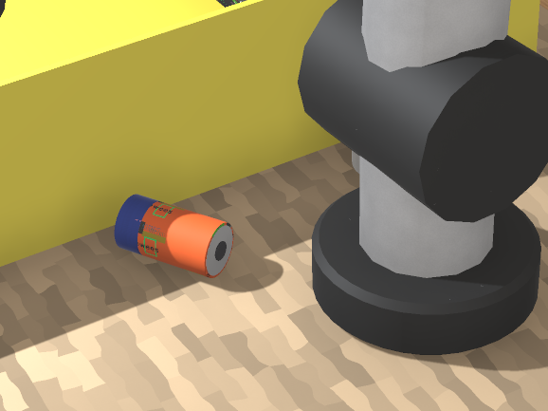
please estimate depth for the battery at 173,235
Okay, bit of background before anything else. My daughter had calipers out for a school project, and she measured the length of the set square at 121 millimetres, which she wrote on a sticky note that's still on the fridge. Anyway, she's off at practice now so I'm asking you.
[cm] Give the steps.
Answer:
Real size ≈ 6.7 cm
Endpoints: (118, 216), (229, 254)
Size in pixels = sqrt((229 - 118)^2 + (254 - 216)^2) = 117 px
Focal length ≈ 1750 px
Distance from the camera = focal length * real size / size in pixels = 1750 * 6.7 / 117 = 100.2 cm
